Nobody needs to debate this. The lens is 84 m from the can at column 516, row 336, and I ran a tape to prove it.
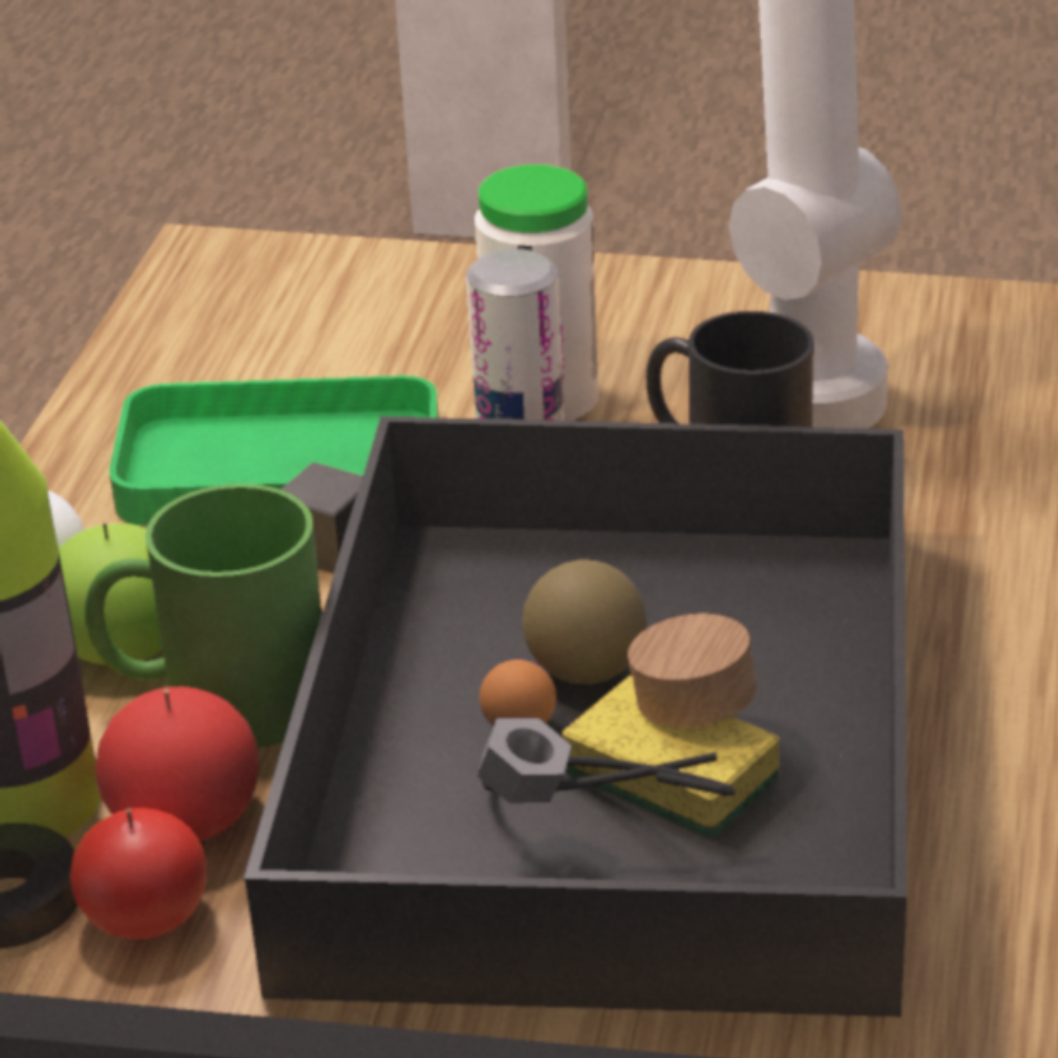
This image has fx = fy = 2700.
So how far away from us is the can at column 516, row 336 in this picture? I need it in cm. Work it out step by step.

84 m can't be right, so I'll go by the picture.
True size ≈ 5.2 cm
Endpoints: (471, 337), (559, 333)
Size in the image = √((559 − 471)² + (337 − 333)²) = 88 px
Distance from the camera = focal length × true size ÷ size in the image = 2700 × 5.2 ÷ 88 = 159.5 cm
